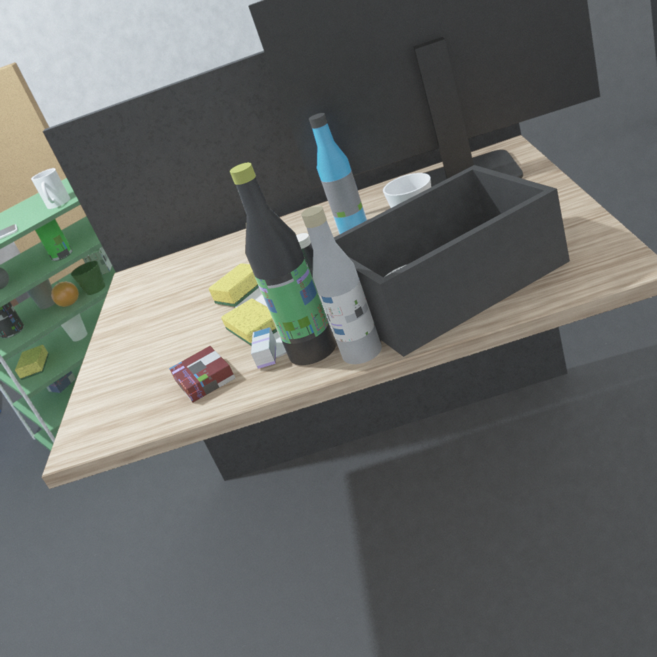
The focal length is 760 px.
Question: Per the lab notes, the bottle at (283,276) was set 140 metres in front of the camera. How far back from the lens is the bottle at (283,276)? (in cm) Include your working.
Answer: 140 metres can't be right, so I'll go by the picture.
Real span ~ 30.6 cm
Endpoints: (240, 164), (315, 363)
Span in the image = sqrt((315 - 240)**2 + (363 - 164)**2) = 213 px
Depth = focal length * real span / span in the image = 760 * 30.6 / 213 = 109.2 cm
